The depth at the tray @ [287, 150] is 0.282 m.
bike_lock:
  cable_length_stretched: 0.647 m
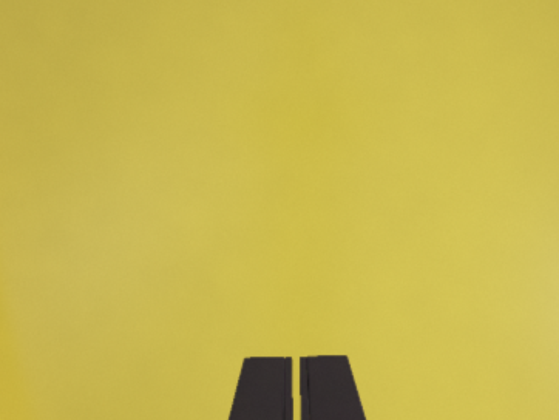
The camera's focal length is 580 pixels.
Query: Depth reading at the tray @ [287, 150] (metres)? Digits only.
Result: 0.282
